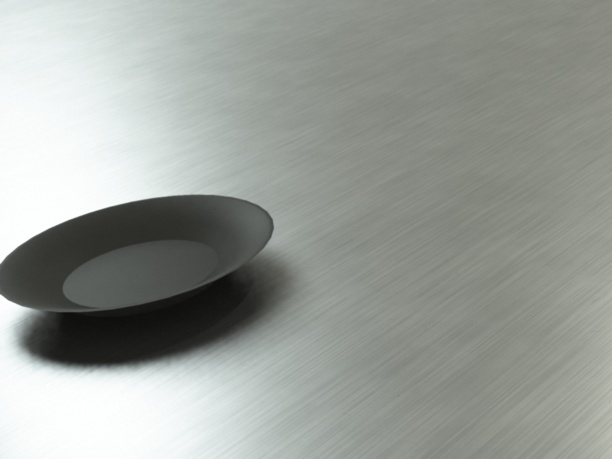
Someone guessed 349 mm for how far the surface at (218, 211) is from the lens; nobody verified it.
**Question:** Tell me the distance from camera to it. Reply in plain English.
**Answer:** Around 704 mm.

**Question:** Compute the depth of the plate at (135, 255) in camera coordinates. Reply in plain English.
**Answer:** That's 687 mm.

